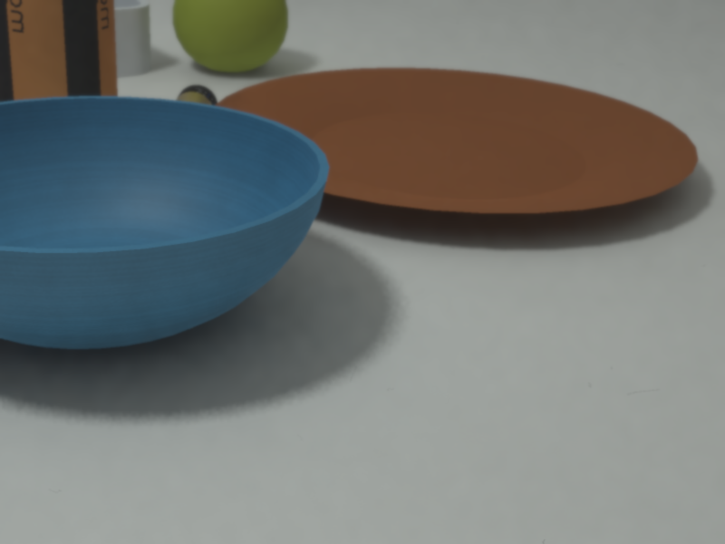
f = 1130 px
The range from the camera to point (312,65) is 710 mm.
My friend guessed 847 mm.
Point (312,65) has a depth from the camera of 710 mm.
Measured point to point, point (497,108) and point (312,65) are 150 mm apart.
